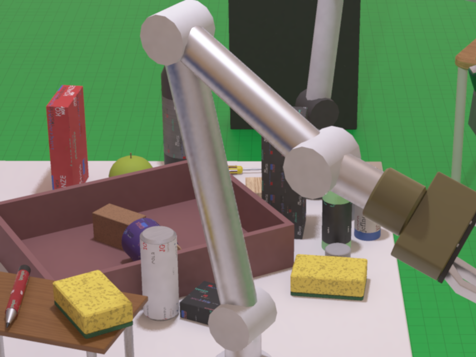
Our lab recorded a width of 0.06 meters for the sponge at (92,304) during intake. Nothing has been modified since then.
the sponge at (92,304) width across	0.06 meters
